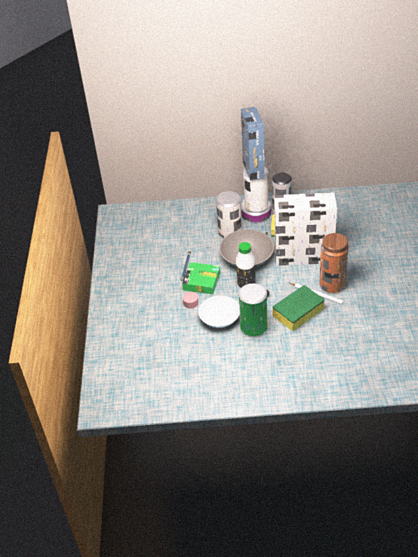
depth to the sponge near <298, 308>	1.88 m
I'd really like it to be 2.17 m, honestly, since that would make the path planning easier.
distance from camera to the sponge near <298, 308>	1.88 m
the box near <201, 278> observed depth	1.99 m
